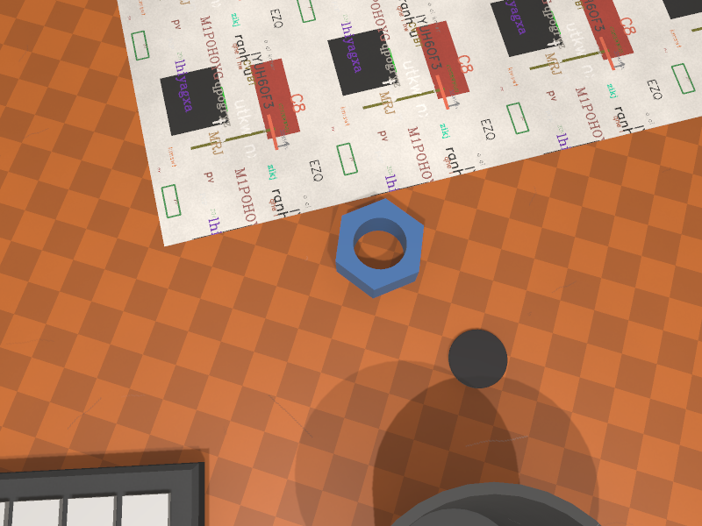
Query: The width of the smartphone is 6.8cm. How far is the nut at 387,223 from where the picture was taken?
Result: 25.7cm
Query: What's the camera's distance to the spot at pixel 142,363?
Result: 25.6cm
